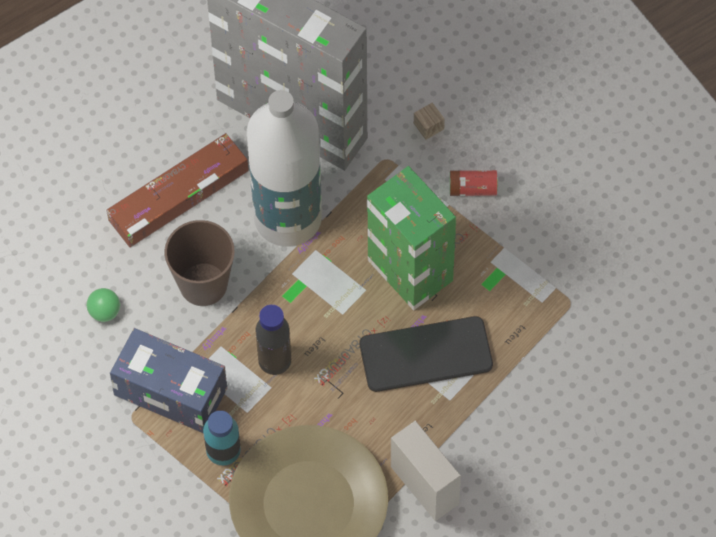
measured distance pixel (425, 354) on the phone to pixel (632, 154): 0.4 m
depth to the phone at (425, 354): 4 m
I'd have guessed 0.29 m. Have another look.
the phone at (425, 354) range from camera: 4 m
